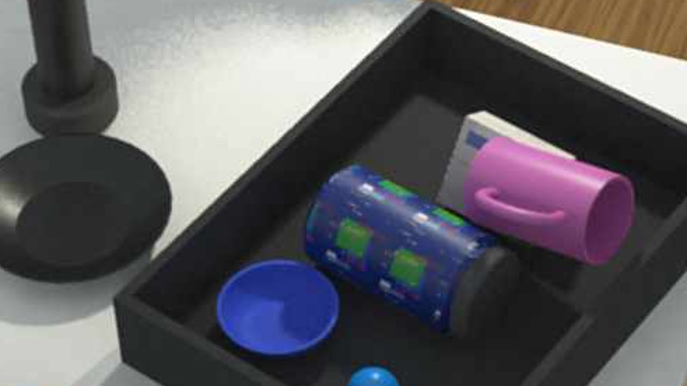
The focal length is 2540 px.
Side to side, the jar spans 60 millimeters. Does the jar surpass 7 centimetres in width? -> No
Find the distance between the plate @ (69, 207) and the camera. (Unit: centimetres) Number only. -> 151
